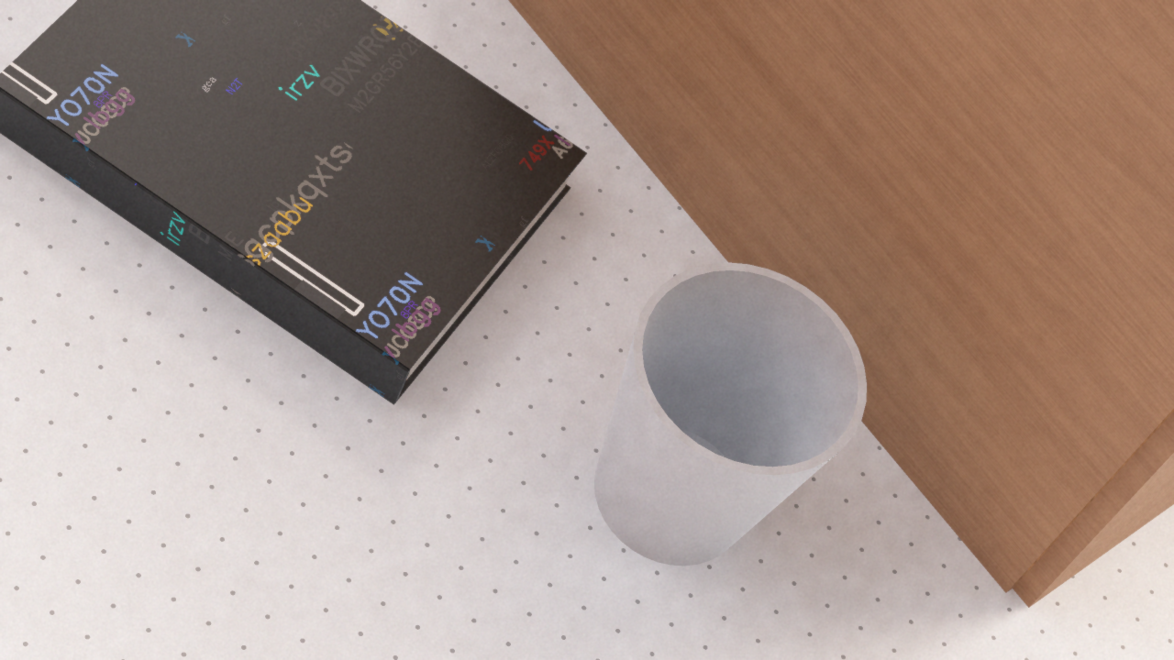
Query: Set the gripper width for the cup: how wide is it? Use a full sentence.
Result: The cup measures 74 mm across.
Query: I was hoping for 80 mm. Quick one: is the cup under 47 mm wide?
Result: Nope
